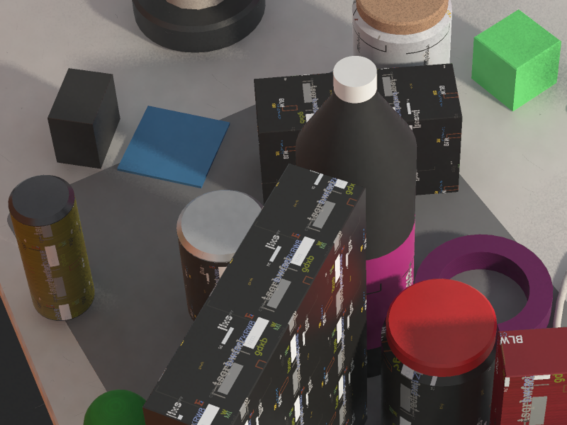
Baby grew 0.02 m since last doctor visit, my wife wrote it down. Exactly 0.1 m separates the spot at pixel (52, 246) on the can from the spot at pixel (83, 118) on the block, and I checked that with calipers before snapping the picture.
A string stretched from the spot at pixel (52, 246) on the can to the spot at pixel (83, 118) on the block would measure 0.1 m.
